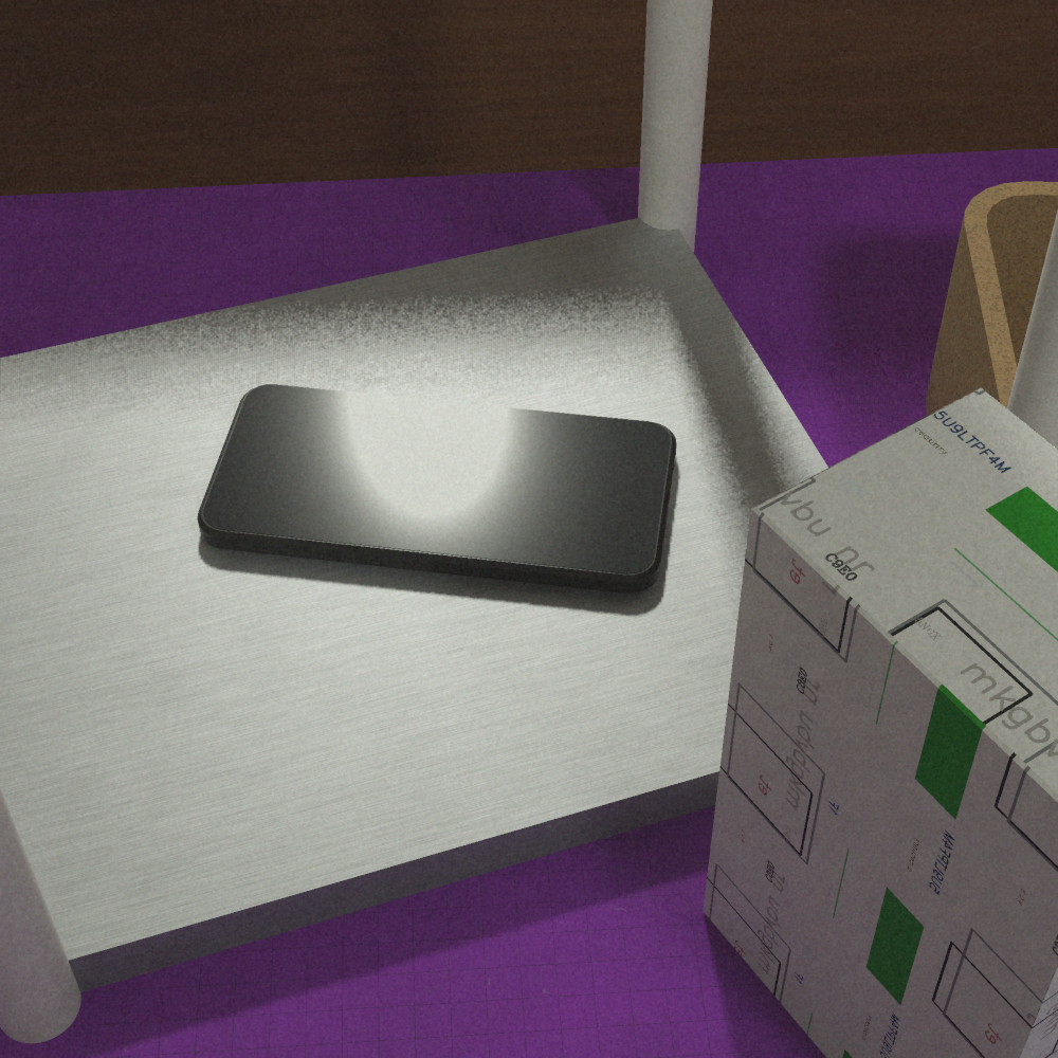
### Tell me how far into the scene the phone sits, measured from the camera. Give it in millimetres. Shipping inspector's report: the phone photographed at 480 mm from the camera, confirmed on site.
In camera coordinates, the phone has a depth of 480 mm.

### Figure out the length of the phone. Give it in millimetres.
The true length of the phone, not its pixel size, is 121 mm.

